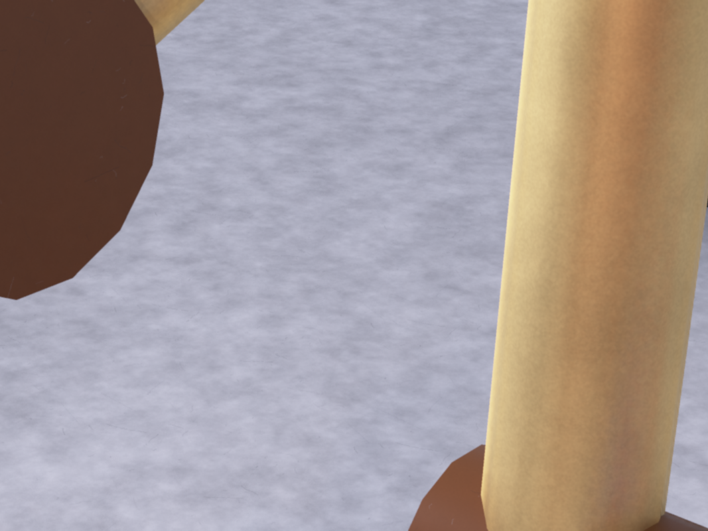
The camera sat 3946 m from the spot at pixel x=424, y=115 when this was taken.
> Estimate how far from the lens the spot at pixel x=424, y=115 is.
It looks closer to 3946 millimeters, so I'd double-check that 3946 m.
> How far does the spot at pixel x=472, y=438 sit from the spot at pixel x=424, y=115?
1355 millimeters
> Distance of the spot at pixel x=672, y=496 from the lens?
2577 millimeters
